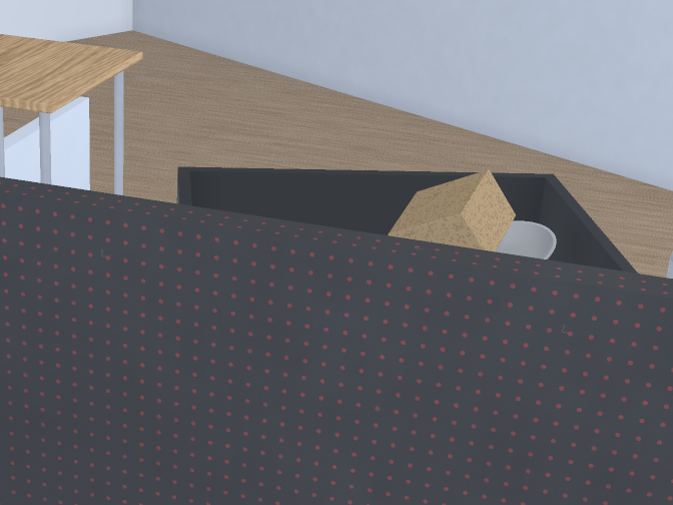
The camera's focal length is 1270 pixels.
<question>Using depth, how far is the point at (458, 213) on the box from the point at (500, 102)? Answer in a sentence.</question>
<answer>Measured in 3D, the distance from the point at (458, 213) on the box to the point at (500, 102) is 3.078 m.</answer>
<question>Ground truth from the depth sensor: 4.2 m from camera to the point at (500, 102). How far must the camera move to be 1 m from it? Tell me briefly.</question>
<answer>That comes to 3.2 m.</answer>
